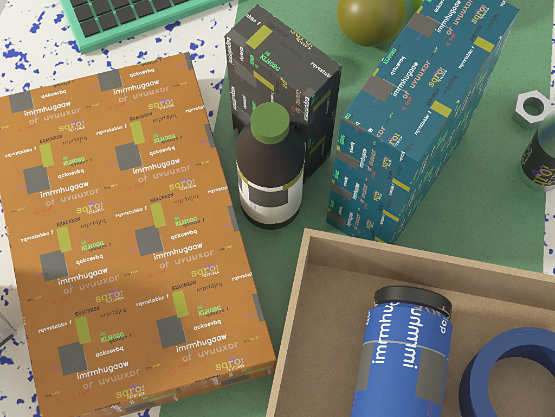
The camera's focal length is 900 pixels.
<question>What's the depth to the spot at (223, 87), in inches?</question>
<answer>35.2 inches.</answer>
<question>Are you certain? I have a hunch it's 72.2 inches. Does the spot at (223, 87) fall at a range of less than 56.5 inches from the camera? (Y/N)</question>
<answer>Y.</answer>
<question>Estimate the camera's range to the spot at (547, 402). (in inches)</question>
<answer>30.6 inches.</answer>
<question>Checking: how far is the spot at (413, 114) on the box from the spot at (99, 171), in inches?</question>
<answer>11.9 inches.</answer>
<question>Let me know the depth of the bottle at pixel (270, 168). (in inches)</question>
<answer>28.5 inches.</answer>
